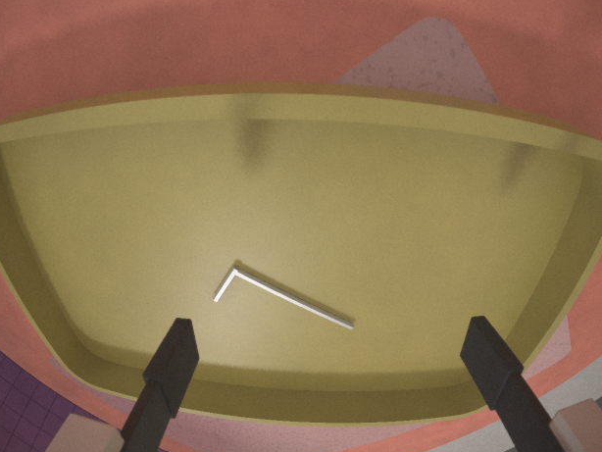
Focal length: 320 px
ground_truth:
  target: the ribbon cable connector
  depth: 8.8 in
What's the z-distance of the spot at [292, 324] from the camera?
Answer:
6.5 in.
